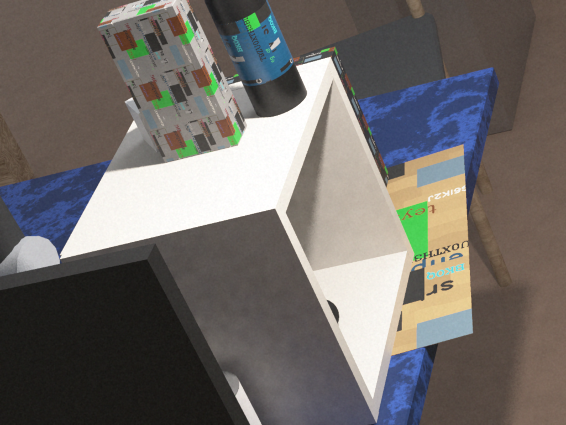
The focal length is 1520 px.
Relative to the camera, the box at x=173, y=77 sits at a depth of 1.551 meters.
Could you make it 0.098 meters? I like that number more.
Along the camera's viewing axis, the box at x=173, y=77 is 1.551 meters out.
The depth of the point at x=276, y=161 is 1.515 meters.
